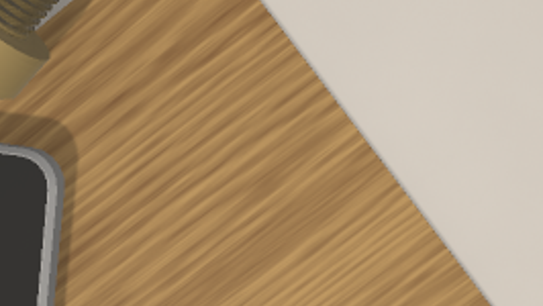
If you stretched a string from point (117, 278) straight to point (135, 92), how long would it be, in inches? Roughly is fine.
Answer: 2 in or so.
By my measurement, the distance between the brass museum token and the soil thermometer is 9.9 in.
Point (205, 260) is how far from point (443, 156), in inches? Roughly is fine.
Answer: Somewhere around 3 in.
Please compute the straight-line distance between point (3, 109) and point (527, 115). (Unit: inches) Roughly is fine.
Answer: It comes to 6 in.
